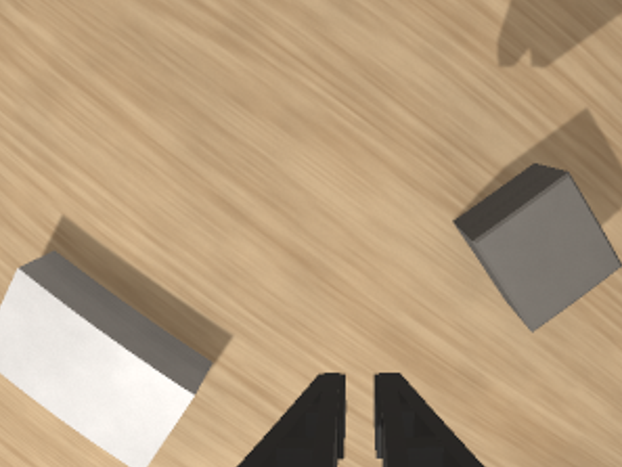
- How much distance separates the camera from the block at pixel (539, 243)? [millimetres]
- It's roughly 200 millimeters from the lens.
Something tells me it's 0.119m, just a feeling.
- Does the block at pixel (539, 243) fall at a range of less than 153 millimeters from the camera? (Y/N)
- N
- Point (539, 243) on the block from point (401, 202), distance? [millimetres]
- I get 65 millimeters.
